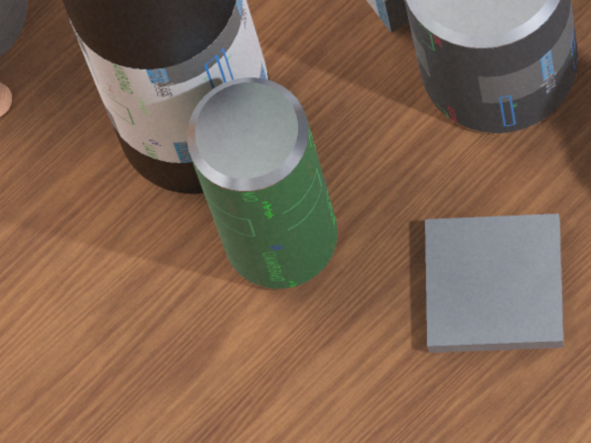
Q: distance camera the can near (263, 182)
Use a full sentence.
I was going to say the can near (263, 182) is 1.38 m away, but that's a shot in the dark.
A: The can near (263, 182) sits 1.77 m from the camera.
